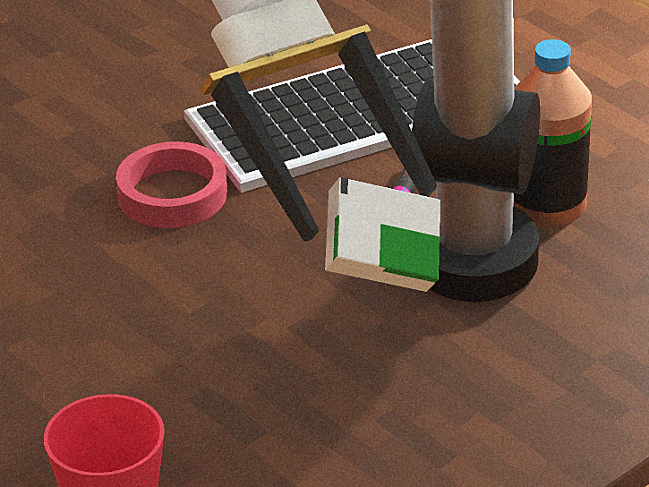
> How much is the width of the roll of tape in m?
0.1 meters.
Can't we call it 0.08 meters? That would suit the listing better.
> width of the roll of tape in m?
0.1 meters.
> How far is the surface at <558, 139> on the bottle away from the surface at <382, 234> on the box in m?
0.45 meters.
